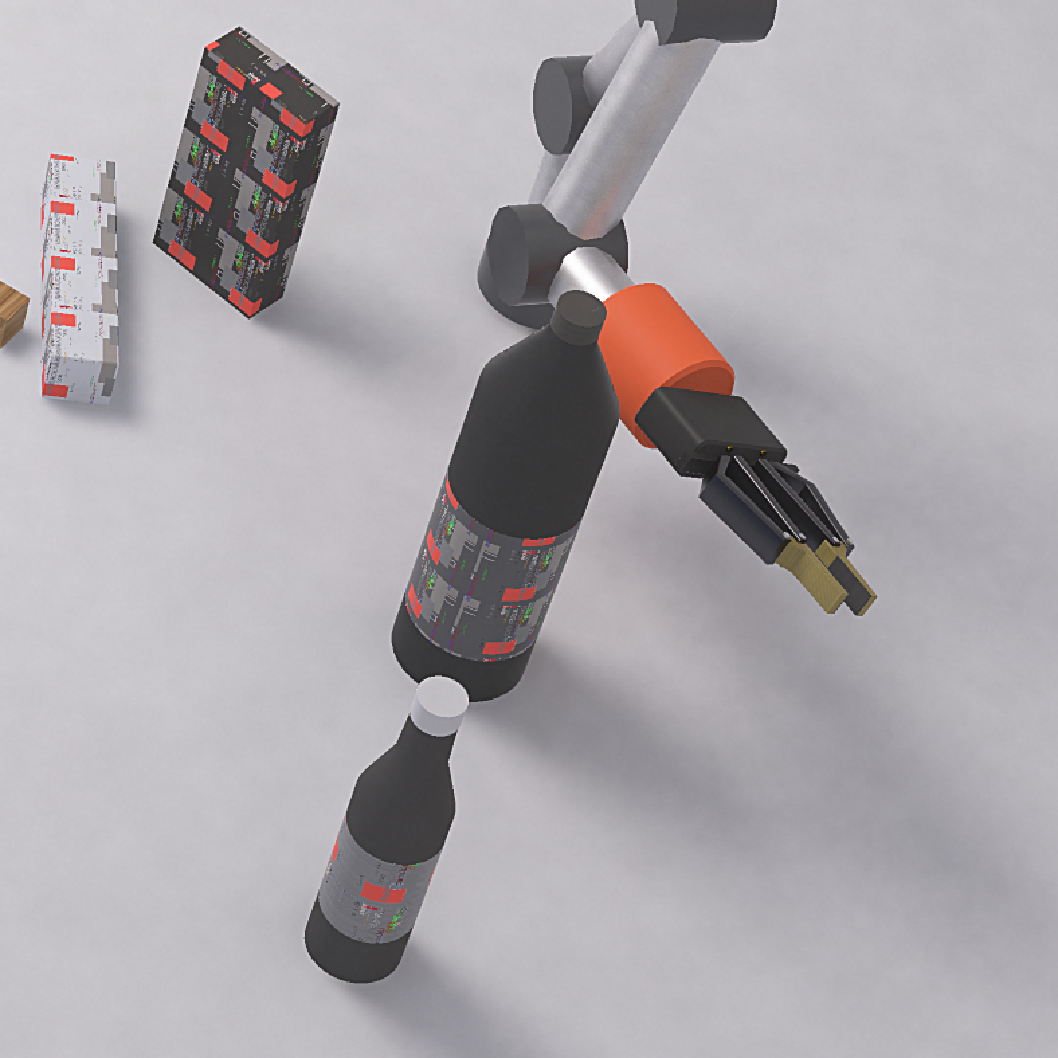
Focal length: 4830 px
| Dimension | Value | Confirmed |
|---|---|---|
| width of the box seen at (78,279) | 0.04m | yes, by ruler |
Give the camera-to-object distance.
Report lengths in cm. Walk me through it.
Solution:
Actual size = 4.0 cm (given)
Endpoints: (40, 279), (117, 279)
Apparent size = 117 - 40 = 77 px
Depth = focal length * actual size / apparent size = 4830 * 4.0 / 77 = 250.9 cm
